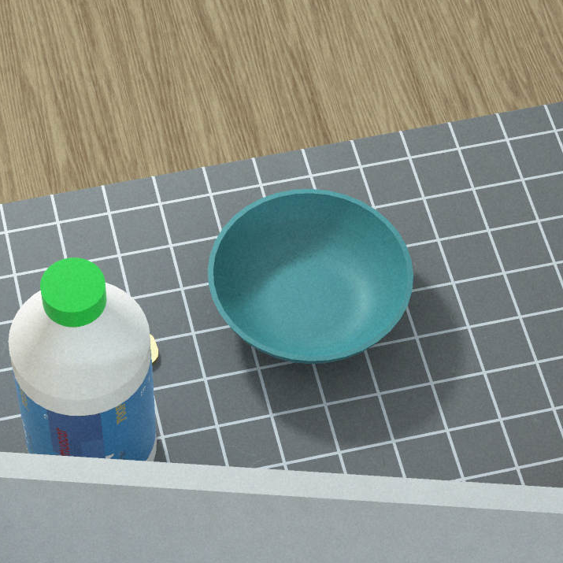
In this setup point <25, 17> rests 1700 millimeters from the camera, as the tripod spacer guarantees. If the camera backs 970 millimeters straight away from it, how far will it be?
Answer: It works out to 2670 millimeters.
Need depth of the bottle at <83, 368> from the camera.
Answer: The depth is 667 millimeters.
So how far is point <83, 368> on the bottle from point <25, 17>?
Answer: Straight line: 1079 millimeters.
